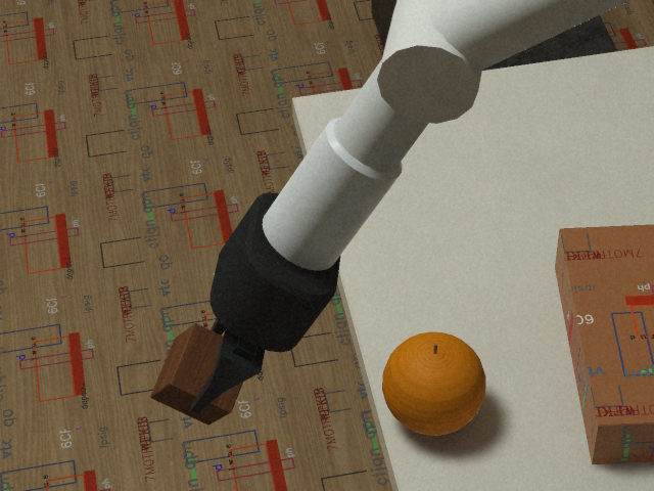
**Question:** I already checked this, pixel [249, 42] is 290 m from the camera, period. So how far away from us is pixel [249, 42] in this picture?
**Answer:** About 289 centimeters, going by the photo. Is 290 m a typo?

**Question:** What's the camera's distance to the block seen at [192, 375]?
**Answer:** Roughly 97 centimeters.

